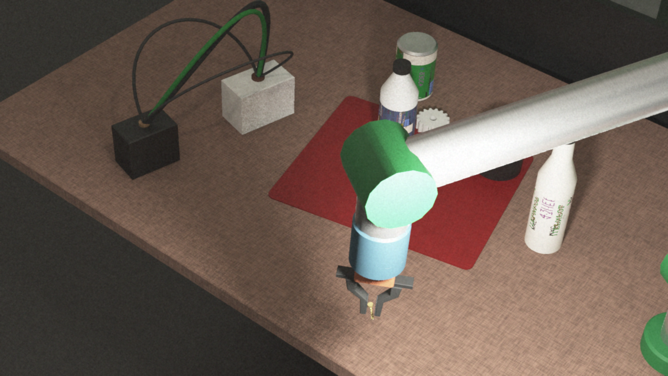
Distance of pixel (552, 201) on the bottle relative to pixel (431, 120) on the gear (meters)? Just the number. 0.37
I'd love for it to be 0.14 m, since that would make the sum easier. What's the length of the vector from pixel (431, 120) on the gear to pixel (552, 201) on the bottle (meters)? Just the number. 0.37
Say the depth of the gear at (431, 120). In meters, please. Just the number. 2.06
